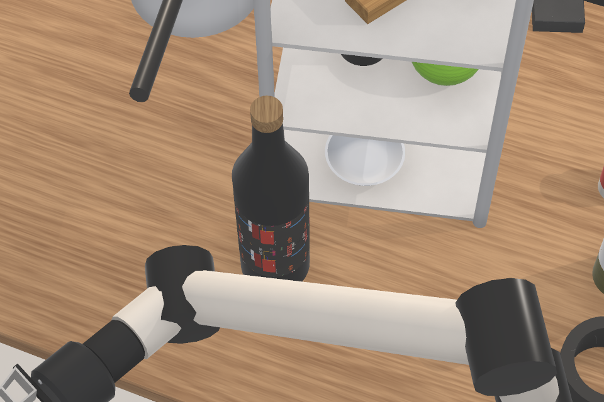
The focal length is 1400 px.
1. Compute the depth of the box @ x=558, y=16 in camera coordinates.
167.7 cm
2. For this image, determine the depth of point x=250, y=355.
147.9 cm
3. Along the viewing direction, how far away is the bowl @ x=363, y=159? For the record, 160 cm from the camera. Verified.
160 cm
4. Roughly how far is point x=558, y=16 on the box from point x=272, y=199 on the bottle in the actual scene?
52.2 cm
